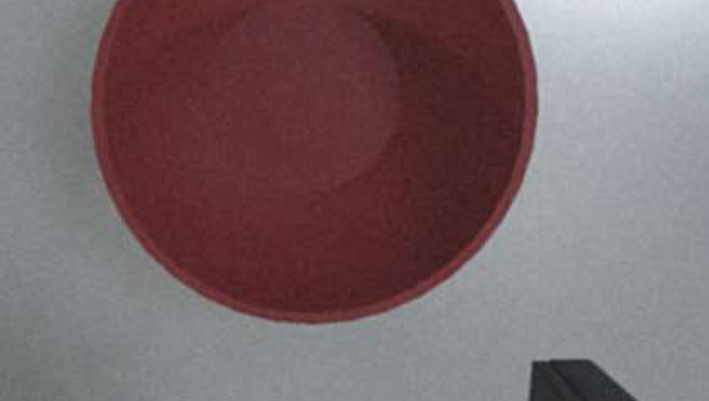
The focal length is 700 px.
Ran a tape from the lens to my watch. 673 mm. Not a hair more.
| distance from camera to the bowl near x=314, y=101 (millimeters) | 201 |
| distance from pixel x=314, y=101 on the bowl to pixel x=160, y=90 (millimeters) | 45 |
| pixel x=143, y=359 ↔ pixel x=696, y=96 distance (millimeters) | 183 |
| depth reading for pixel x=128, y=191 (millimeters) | 168 |
